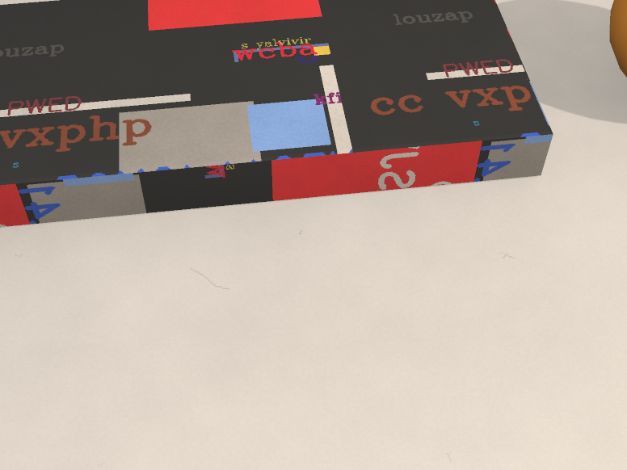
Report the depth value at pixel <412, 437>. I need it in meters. Looks like 0.24 meters.
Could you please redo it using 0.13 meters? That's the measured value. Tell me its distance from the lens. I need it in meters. It's 0.13 meters.
